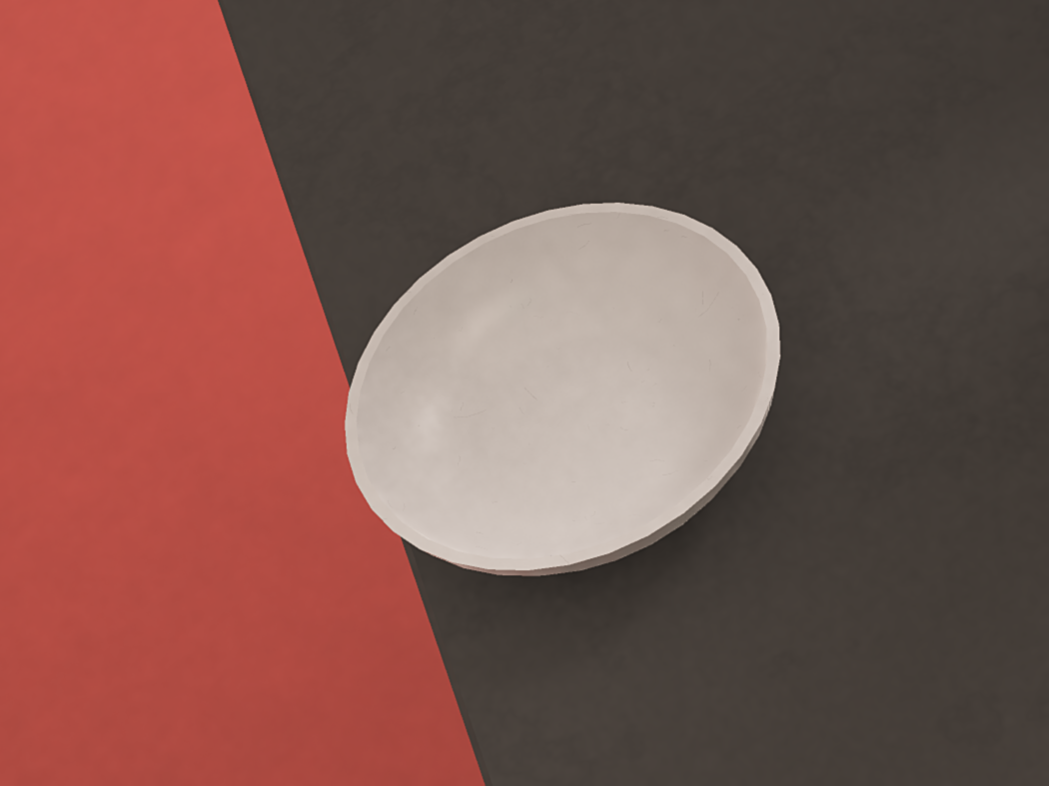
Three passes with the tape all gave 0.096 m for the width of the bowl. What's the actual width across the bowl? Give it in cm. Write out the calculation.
Physical span ≈ 9.6 cm (your figure)
No estimate is needed, so the answer is 9.6 cm.
